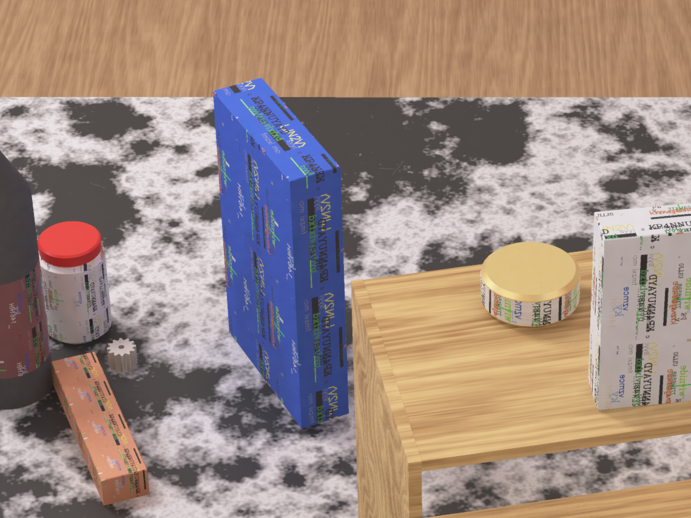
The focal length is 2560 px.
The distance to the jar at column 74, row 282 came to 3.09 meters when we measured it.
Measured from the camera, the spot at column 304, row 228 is 2.85 meters away.
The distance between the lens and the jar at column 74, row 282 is 3.09 meters.
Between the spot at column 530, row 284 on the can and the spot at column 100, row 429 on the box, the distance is 0.64 meters.
